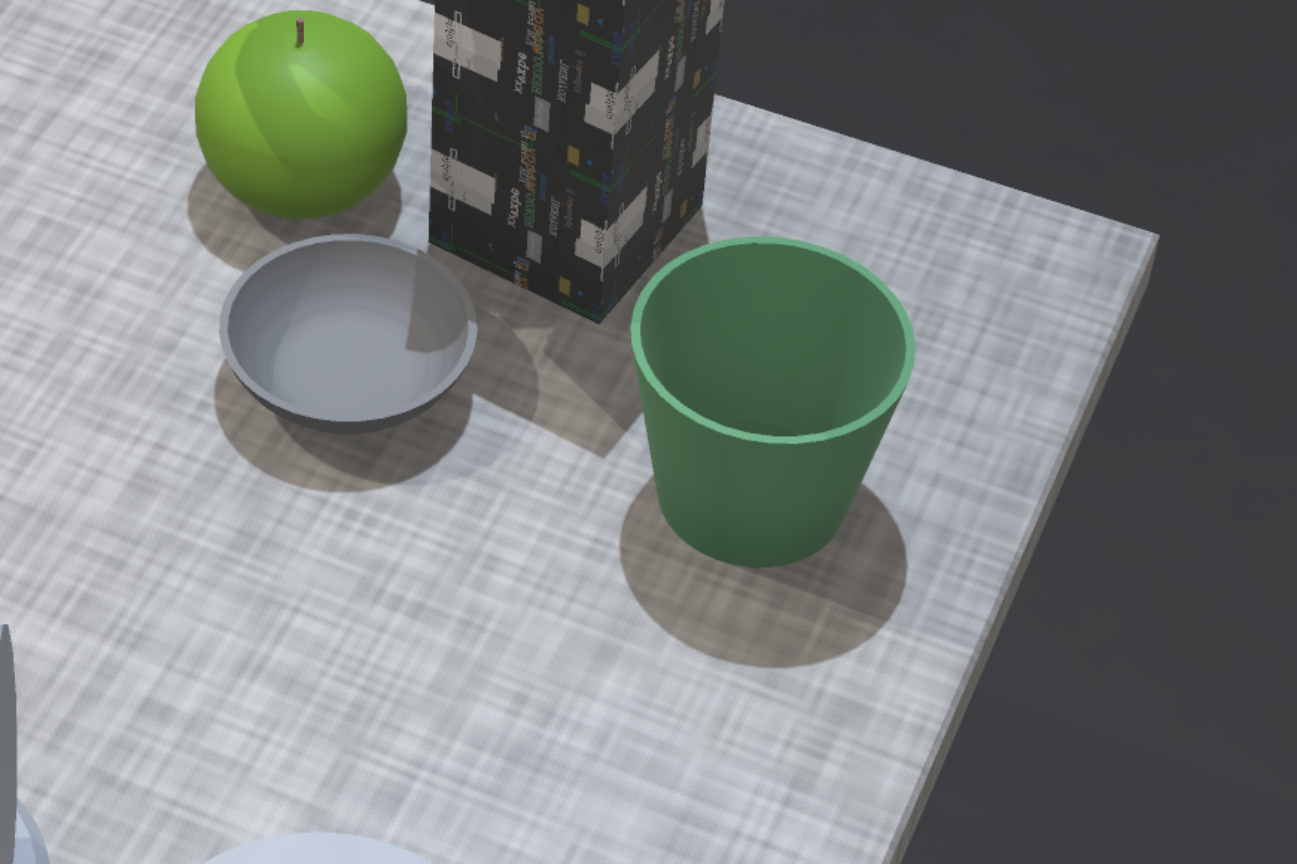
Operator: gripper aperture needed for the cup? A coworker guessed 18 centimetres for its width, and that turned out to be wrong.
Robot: Looks like 8.4 centimetres.
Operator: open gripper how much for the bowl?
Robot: Somewhere near 8.7 centimetres.
